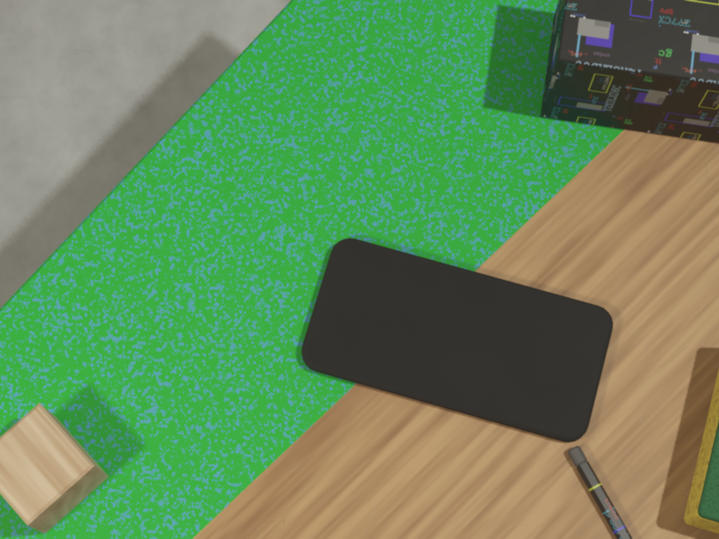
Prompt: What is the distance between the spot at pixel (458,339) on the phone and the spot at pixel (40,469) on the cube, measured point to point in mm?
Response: Approx. 220 mm

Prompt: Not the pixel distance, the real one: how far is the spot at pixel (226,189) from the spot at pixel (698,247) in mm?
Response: Approx. 256 mm

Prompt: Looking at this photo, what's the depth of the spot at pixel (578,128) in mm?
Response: Approx. 790 mm

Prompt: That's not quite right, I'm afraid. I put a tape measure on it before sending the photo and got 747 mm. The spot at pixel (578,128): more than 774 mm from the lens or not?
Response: No

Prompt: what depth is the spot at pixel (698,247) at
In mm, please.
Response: Approx. 728 mm

